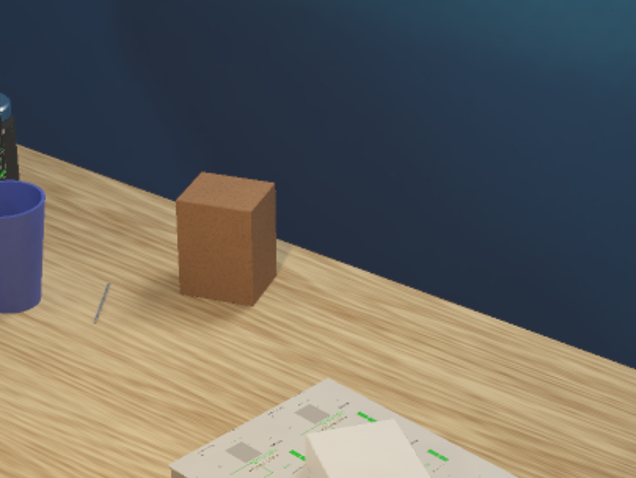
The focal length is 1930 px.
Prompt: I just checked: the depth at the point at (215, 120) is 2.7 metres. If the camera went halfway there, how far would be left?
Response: 1.35 metres.

